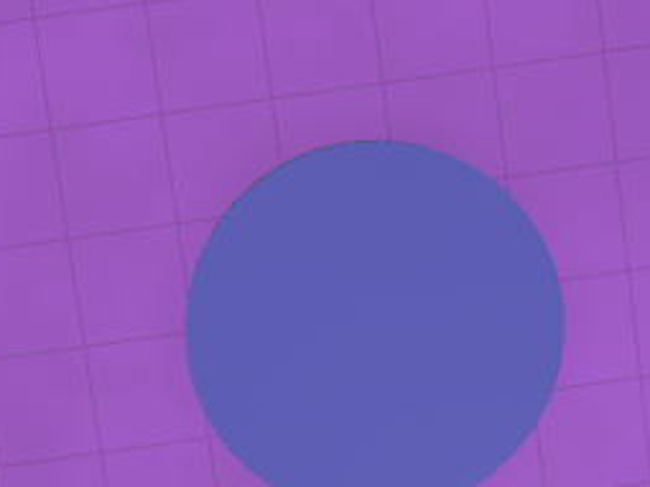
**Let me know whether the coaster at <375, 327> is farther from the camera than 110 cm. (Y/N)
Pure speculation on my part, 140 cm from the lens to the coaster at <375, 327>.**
N

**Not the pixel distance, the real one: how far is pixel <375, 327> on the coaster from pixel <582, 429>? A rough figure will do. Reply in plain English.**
Just about 6 cm.

